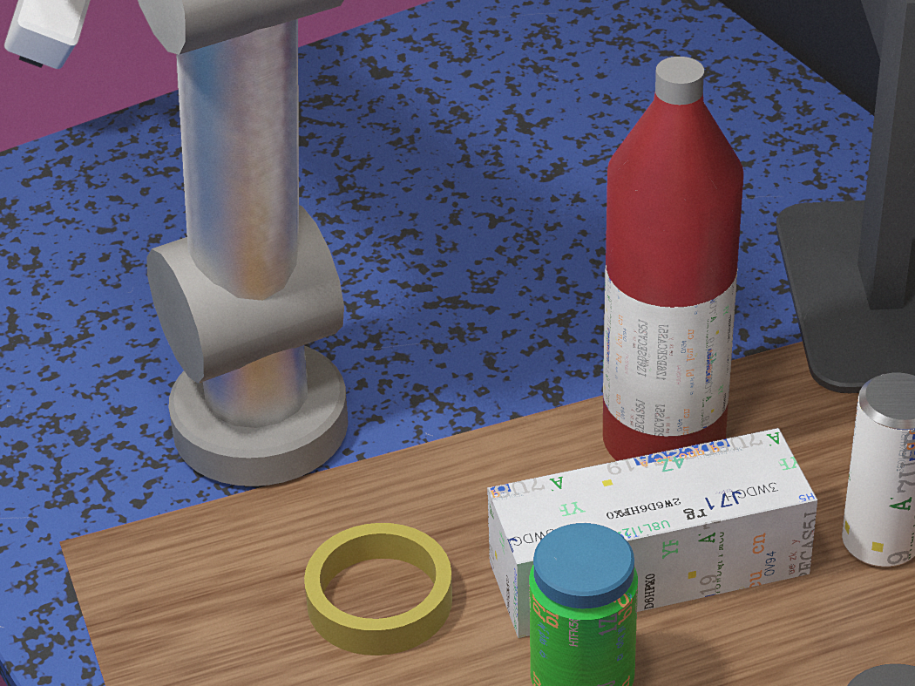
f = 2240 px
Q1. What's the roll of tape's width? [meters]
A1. roughly 0.09 meters

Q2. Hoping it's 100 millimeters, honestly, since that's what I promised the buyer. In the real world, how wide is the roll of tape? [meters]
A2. 0.09 meters

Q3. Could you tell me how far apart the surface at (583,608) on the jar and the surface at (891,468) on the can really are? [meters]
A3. 0.23 meters or so.

